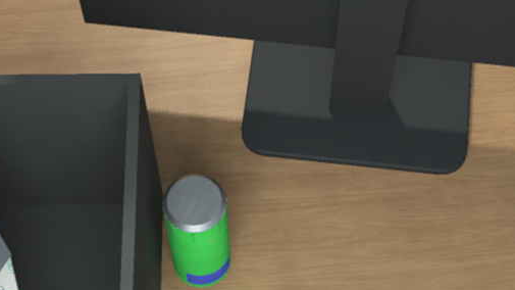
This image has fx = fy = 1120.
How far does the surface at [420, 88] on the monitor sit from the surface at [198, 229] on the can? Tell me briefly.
About 317 mm.
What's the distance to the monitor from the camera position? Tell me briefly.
1107 mm or so.
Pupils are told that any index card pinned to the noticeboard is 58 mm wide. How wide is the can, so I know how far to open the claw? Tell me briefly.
I'd say 50 mm.
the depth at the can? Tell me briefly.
Around 912 mm.
